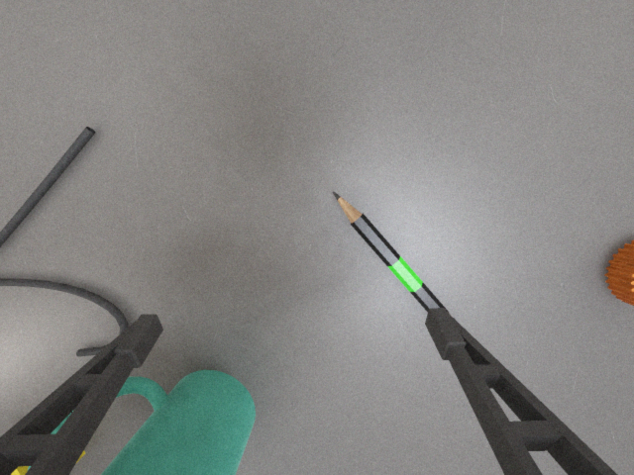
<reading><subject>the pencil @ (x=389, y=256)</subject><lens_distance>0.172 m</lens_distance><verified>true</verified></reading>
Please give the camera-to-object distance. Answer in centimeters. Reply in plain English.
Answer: The distance between the lens and the pencil @ (x=389, y=256) is 17.2 cm.
